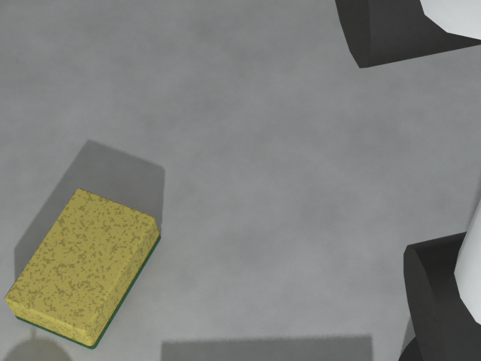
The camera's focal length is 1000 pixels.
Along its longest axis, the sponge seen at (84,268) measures 116 mm.
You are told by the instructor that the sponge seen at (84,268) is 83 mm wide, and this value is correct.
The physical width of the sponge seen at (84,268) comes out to 83 mm.
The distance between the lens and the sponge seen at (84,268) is 820 mm.
